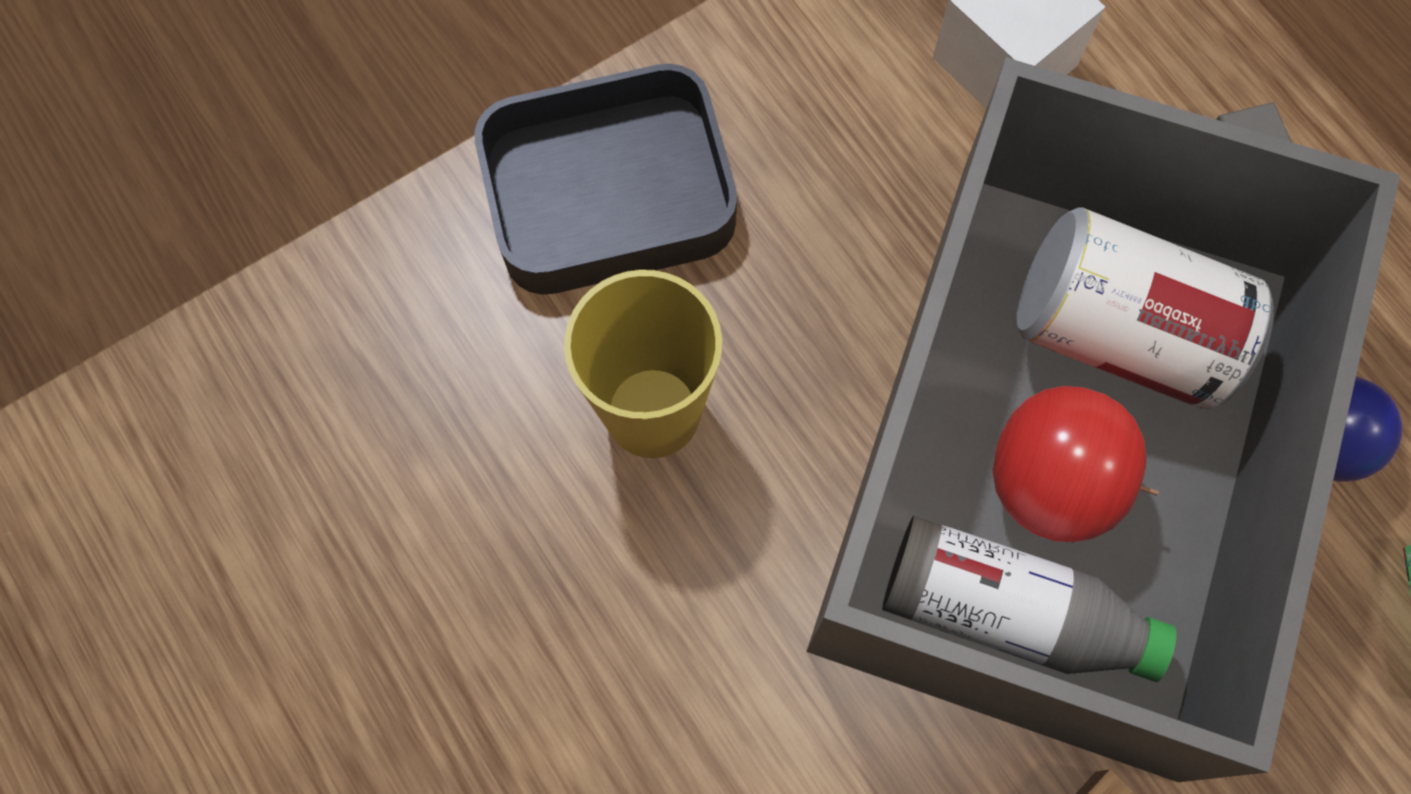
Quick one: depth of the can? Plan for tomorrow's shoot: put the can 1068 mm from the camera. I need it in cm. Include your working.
Real span ≈ 7.2 cm
Endpoints: (1120, 376), (1172, 244)
Apparent span = √((1172 − 1120)² + (376 − 244)²) = 142 px
Focal length ≈ 1370 px
Distance = focal length × real span / apparent span = 1370 × 7.2 / 142 = 69.5 cm
